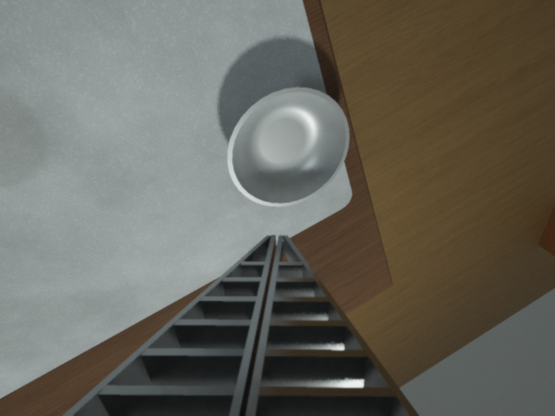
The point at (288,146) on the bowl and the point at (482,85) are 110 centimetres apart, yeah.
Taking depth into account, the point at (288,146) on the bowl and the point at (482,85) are 110 centimetres apart.
